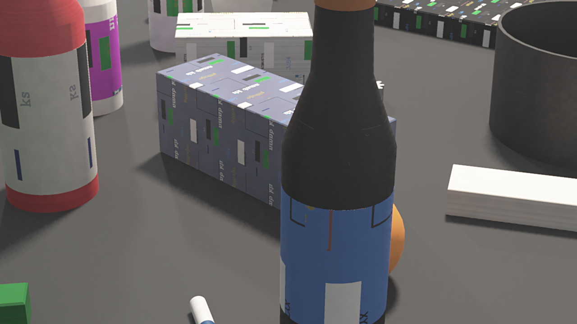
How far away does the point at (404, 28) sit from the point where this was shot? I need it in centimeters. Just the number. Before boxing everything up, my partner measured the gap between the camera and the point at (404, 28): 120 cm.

120

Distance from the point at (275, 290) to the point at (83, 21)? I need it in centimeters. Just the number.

26

